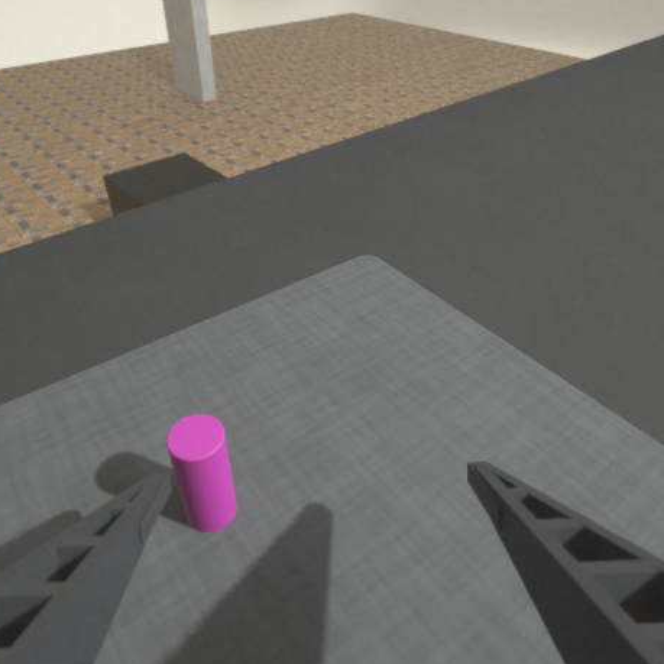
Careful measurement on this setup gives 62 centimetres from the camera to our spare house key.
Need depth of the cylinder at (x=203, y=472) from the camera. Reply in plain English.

It's about 17 centimetres away.

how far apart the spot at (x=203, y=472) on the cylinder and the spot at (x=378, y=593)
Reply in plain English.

About 7.1 centimetres, straight-line.

